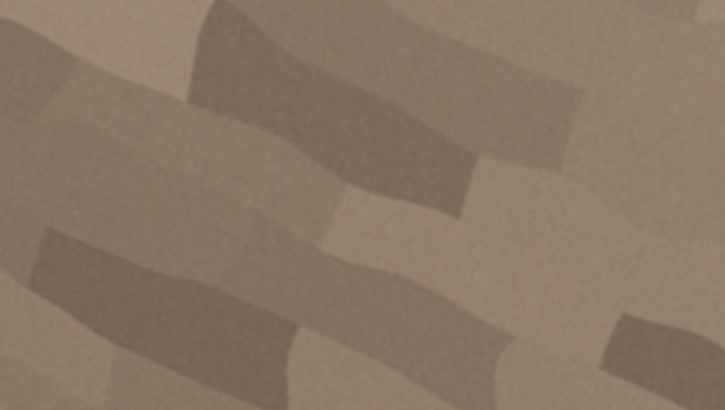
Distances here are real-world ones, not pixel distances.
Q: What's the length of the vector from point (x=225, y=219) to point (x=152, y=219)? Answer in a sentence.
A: It's about 1.2 cm.
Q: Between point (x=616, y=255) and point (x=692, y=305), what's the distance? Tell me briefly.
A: Just about 1.3 cm.
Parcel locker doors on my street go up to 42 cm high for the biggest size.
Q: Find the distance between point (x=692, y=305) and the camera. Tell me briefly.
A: 19.6 cm, roughly.
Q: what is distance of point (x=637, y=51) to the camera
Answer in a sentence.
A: It's 18.7 cm away.
